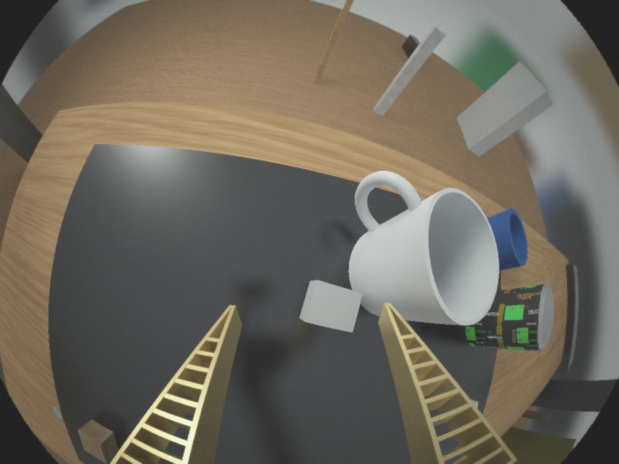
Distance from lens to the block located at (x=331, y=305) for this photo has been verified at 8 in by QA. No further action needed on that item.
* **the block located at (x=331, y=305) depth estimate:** 8 in
